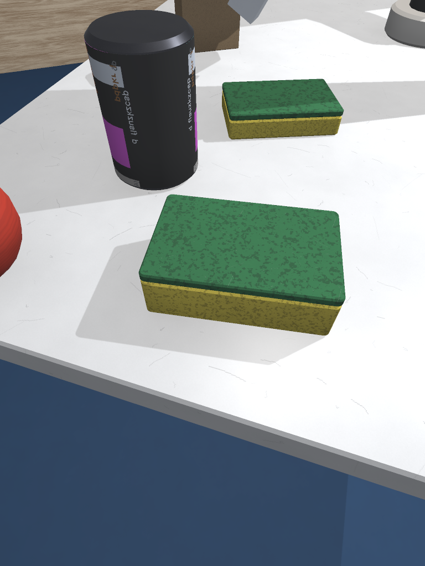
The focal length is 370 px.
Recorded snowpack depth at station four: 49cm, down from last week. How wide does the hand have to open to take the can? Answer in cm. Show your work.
Depth ≈ 26.9 cm
Endpoints: (99, 102), (195, 97)
Size in the image = √((195 − 99)² + (102 − 97)²) = 96 px
Physical size = depth × size in the image / focal length = 26.9 × 96 / 370 = 7.0 cm
